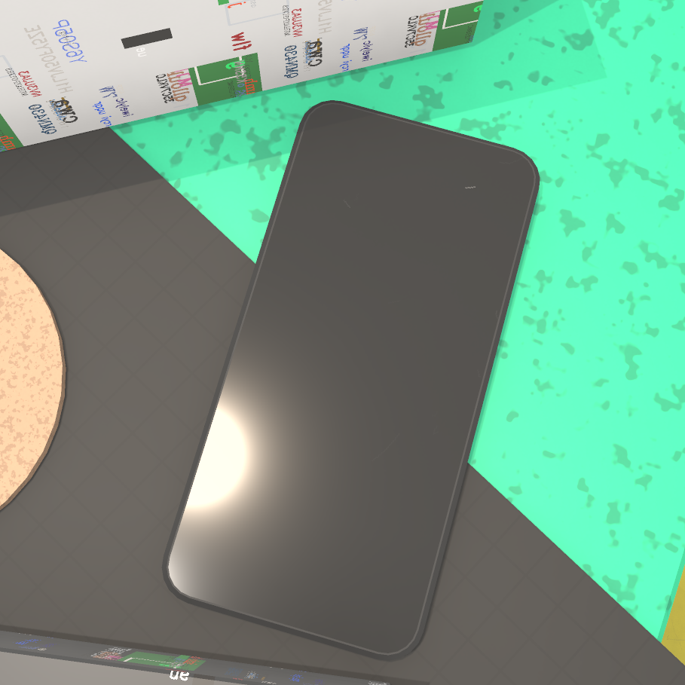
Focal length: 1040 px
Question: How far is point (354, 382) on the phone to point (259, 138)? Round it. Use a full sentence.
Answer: Taking depth into account, point (354, 382) on the phone and point (259, 138) are 0.08 metres apart.

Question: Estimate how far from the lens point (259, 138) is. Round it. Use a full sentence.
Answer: Point (259, 138) has a depth from the camera of 0.31 metres.

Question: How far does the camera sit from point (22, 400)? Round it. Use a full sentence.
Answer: The z-distance from the camera to point (22, 400) is 0.29 metres.

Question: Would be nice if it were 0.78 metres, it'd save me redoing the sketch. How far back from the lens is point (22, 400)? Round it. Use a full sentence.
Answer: The depth of point (22, 400) is 0.29 metres.

